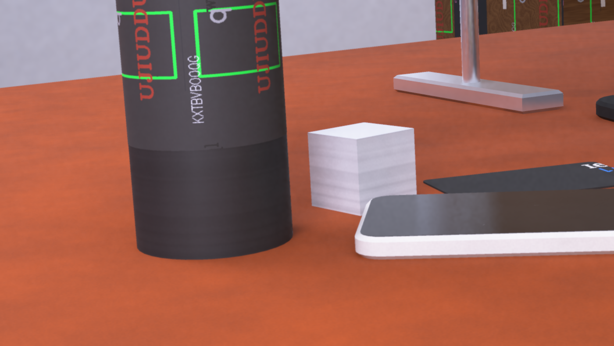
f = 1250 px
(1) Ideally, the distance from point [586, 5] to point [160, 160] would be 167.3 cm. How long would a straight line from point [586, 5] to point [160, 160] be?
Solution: 131.8 cm
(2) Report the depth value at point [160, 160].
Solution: 44.9 cm
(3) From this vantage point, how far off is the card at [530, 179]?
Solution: 55.4 cm
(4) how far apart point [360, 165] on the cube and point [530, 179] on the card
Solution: 9.3 cm
